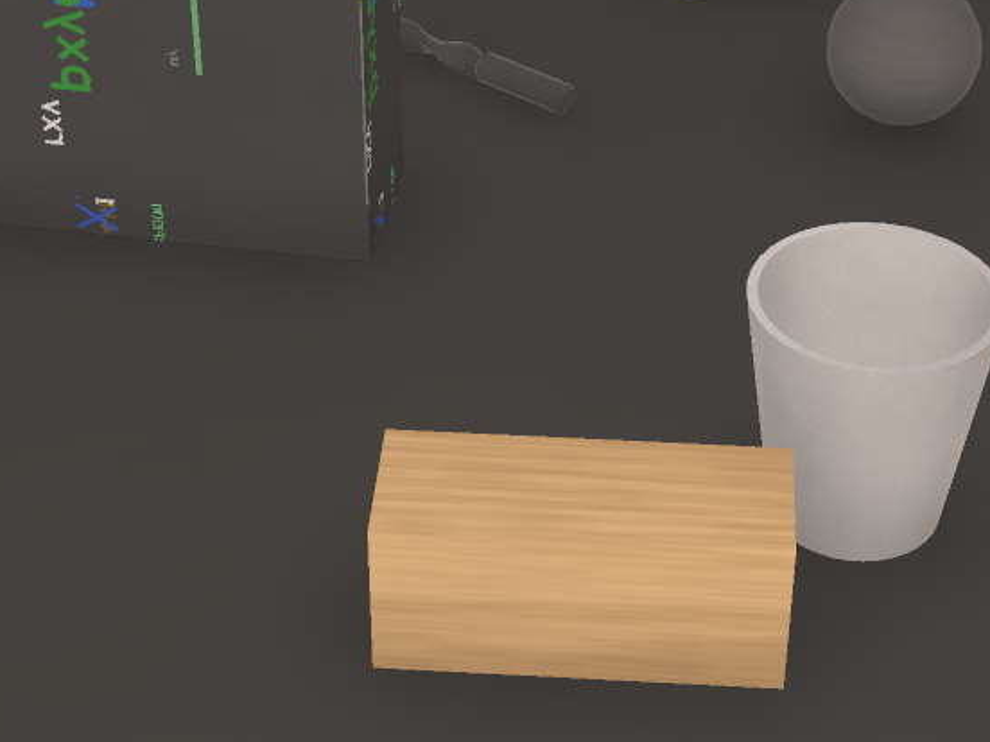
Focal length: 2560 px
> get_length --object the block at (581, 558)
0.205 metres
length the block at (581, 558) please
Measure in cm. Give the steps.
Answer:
Real size ≈ 20.5 cm (from the question)
There's nothing to calculate: the length is 20.5 cm.
